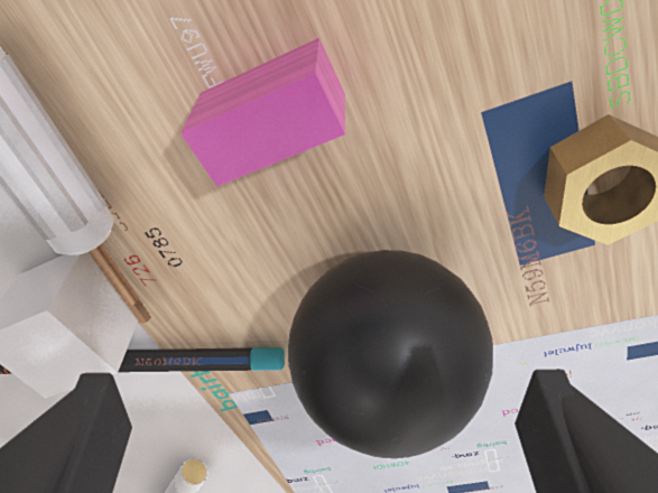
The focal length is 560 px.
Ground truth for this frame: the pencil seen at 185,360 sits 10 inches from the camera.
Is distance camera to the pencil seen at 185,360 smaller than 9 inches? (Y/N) N
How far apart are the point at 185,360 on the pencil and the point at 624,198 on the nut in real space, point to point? 8 inches
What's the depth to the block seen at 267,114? 6 inches
